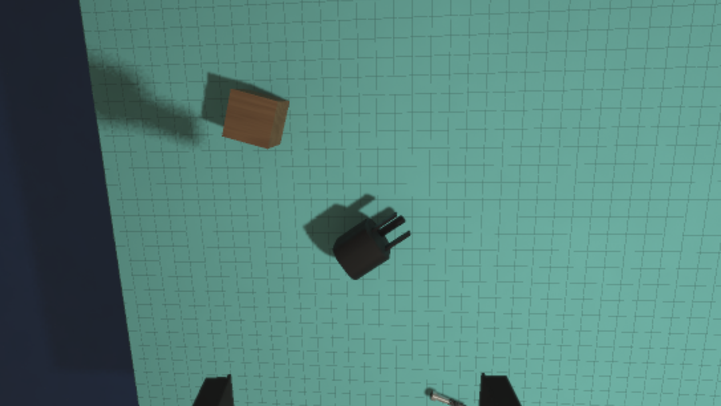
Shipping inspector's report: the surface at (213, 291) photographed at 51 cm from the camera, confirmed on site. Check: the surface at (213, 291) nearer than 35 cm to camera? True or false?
false

